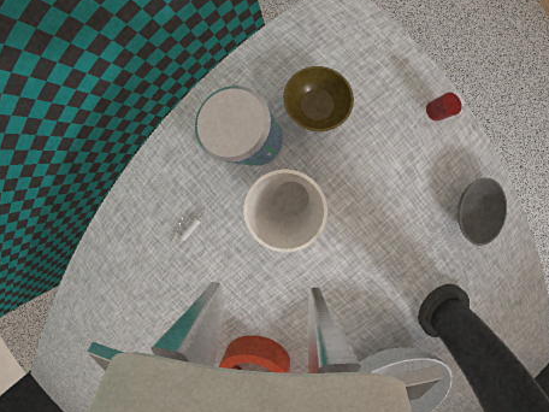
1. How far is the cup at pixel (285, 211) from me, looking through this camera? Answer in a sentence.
The cup at pixel (285, 211) has a depth from the camera of 31.8 cm.
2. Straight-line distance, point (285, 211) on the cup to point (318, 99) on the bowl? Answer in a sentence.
As the crow flies, point (285, 211) on the cup to point (318, 99) on the bowl is 14.9 cm.
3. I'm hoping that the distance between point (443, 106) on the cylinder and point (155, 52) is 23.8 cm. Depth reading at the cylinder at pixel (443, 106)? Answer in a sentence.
The cylinder at pixel (443, 106) has a depth from the camera of 23.7 cm.
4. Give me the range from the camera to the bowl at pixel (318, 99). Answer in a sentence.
The camera is separated from the bowl at pixel (318, 99) by 29.5 cm.
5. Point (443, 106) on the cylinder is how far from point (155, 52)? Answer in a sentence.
A straight line from point (443, 106) on the cylinder to point (155, 52) would be 65 cm long.
